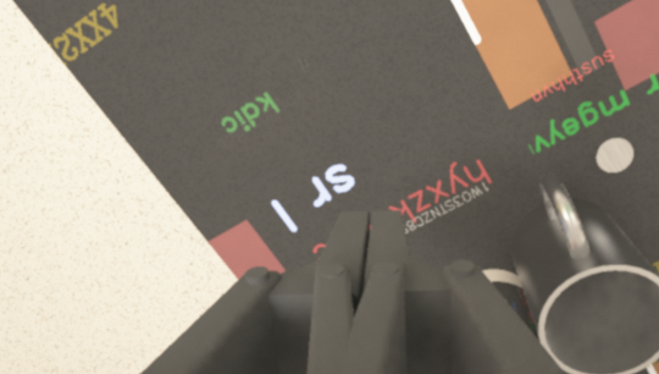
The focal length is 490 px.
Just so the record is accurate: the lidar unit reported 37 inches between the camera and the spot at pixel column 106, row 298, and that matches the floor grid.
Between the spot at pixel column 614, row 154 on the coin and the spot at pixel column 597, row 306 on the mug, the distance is 3 inches.
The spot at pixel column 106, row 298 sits 37 inches from the camera.
